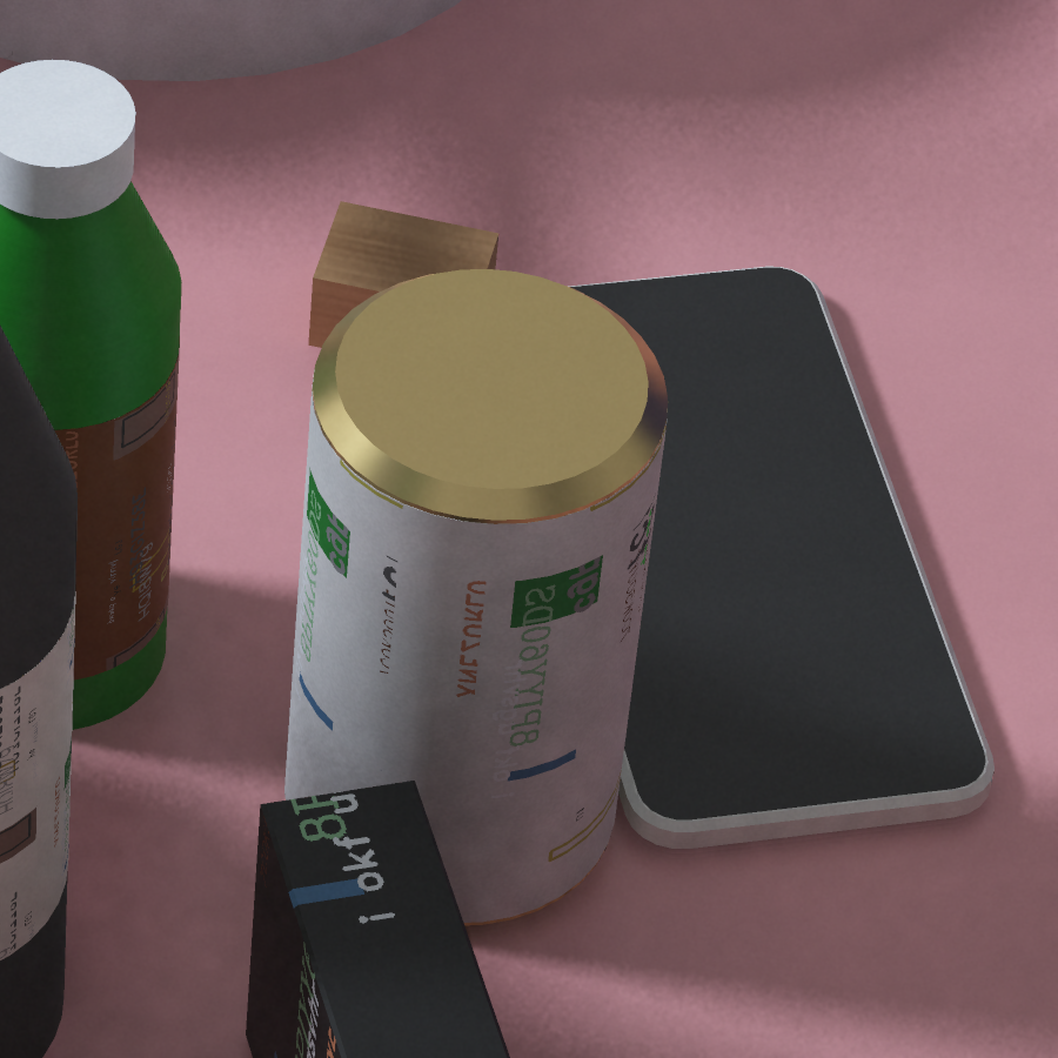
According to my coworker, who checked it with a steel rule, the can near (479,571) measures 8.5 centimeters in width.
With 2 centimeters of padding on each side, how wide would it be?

12.5 centimeters

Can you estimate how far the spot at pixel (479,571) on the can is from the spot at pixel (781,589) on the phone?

19.5 centimeters

